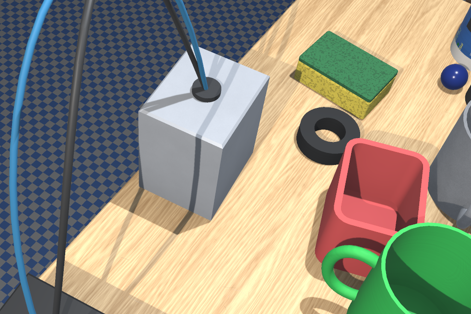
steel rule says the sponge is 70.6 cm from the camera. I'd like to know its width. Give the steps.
Distance from the camera = 70.6 cm (from the question)
Endpoints: (328, 98), (360, 48)
Size in the image = sqrt((360 - 328)^2 + (98 - 48)^2) = 59 px
Focal length: about 660 px
Real size = distance from the camera * size in the image / focal length = 70.6 * 59 / 660 = 6.3 cm
